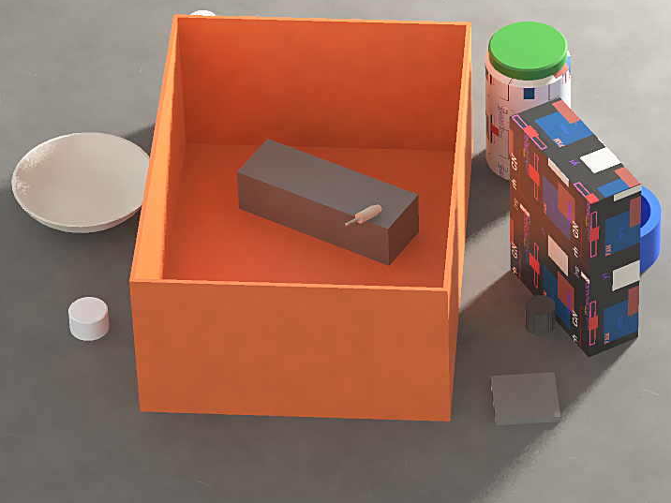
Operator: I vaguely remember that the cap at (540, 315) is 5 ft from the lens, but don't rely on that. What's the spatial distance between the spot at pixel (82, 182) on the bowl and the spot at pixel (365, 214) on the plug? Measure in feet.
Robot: approx. 1.1 ft
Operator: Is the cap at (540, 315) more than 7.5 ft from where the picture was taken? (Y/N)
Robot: Y
